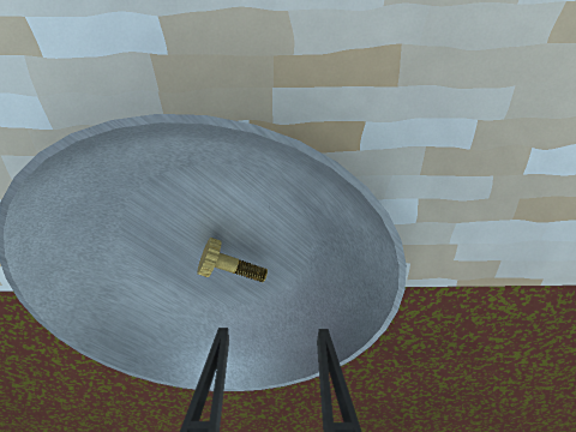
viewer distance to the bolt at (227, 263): 0.198 m.
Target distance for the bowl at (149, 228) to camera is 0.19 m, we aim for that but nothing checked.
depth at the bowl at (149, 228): 0.2 m.
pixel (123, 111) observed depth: 0.165 m.
